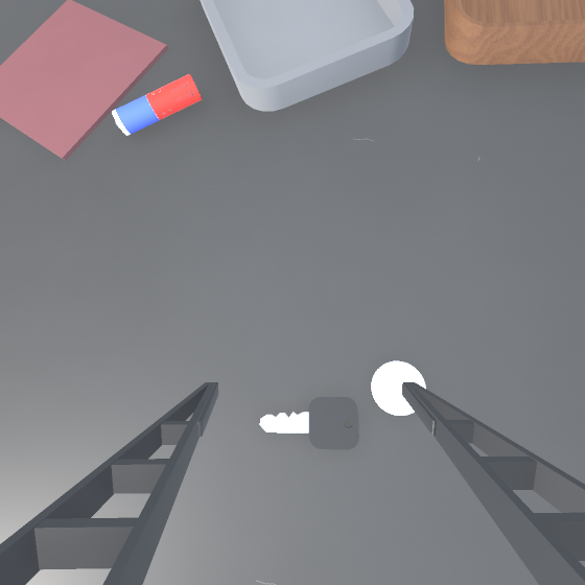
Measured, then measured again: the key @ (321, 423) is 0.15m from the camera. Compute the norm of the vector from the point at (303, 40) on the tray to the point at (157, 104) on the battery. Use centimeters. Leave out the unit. 9.6
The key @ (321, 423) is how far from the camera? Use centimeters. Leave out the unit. 15
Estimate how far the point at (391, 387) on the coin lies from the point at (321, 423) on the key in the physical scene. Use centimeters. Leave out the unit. 3.4
